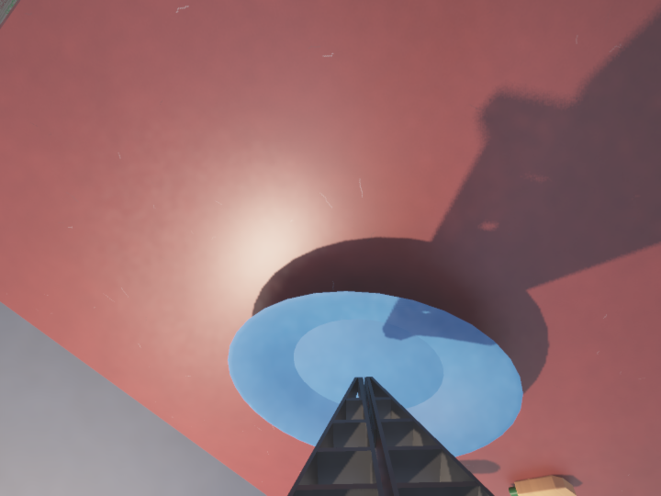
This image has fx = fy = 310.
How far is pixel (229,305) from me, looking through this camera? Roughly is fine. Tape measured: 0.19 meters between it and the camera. 0.19 meters
